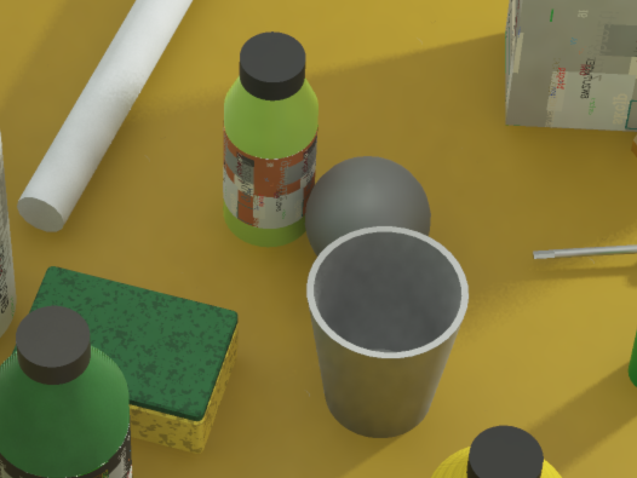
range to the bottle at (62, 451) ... 1.128 meters
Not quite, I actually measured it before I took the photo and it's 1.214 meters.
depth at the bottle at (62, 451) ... 1.214 meters
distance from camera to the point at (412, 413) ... 1.345 meters
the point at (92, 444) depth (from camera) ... 1.218 meters
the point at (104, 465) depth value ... 1.235 meters
